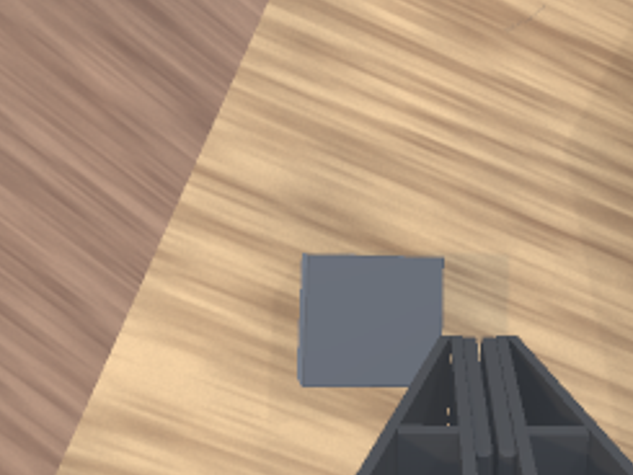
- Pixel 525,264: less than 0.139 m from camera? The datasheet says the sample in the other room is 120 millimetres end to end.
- No
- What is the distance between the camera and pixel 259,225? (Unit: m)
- The camera sees pixel 259,225 at a depth of 0.203 m.
